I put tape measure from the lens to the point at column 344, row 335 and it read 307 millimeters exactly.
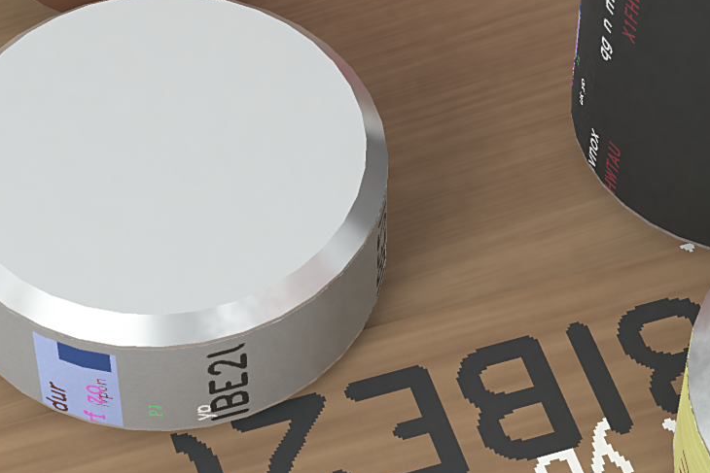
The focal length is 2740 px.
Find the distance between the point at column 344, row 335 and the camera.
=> 307 millimeters
